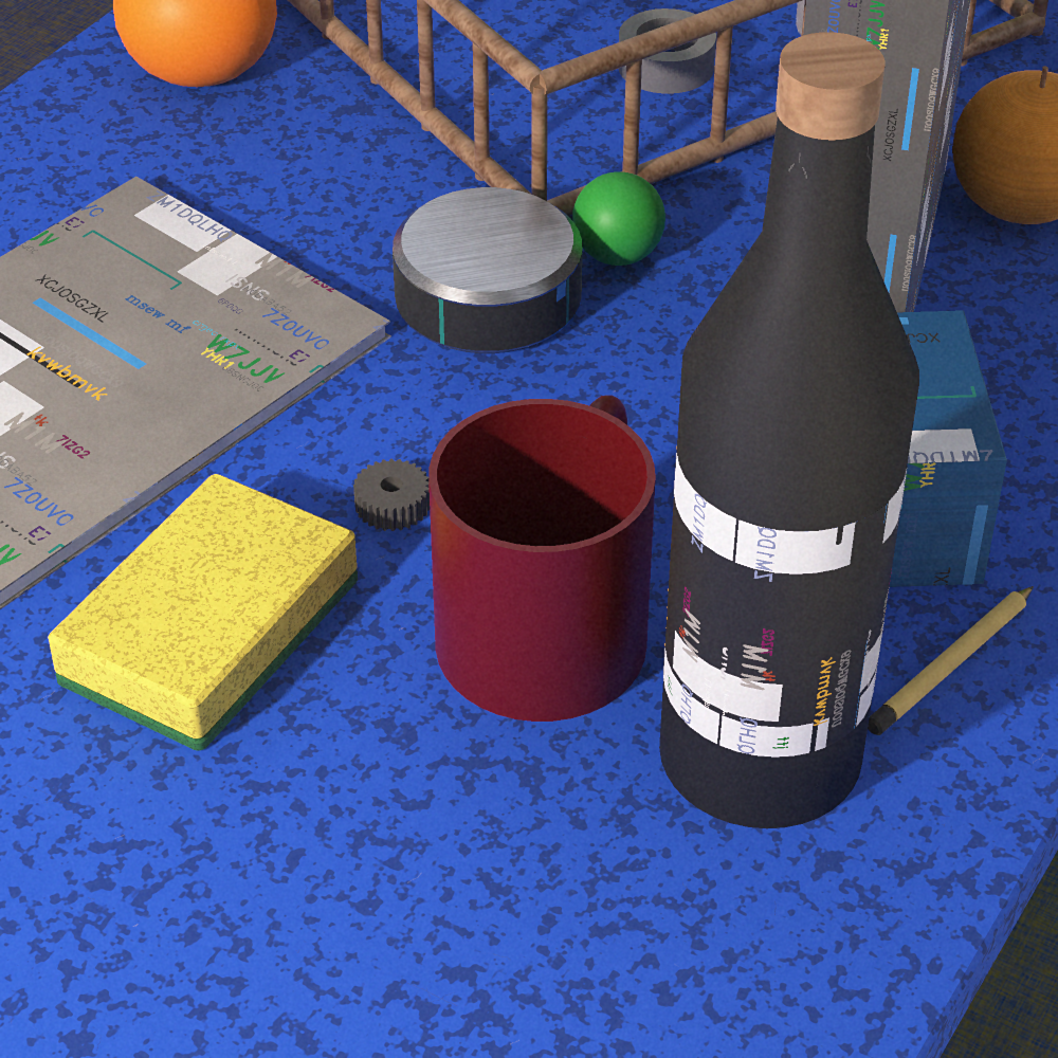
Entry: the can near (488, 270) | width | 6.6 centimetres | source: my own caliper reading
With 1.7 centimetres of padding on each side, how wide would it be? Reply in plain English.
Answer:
It works out to 10 centimetres.
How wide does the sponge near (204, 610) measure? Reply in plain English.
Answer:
For the sponge near (204, 610), the width is 5.9 centimetres.
